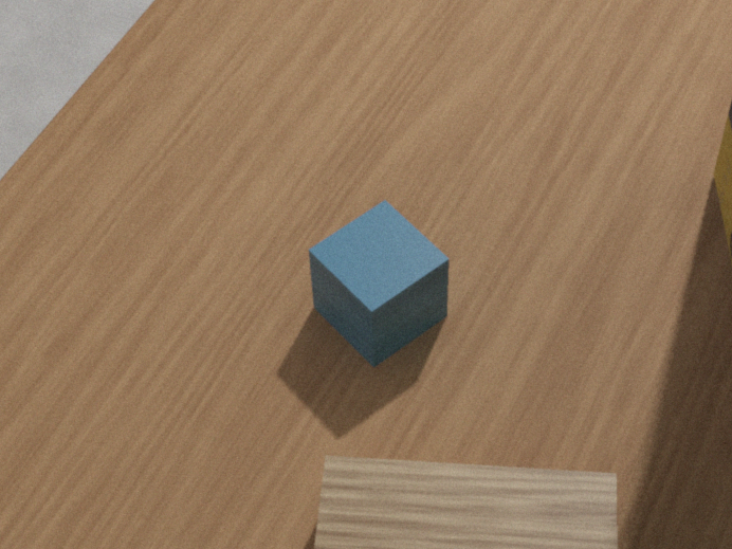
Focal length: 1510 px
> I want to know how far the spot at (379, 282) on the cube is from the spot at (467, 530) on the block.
About 7.9 cm.
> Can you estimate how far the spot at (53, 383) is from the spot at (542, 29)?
About 21.2 cm.
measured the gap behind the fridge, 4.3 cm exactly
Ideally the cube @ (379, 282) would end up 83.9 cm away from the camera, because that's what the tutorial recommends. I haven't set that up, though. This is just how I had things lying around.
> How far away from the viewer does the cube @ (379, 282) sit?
About 43.1 cm.
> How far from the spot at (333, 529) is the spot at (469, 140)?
About 16.1 cm.
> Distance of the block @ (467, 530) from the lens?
About 39 cm.
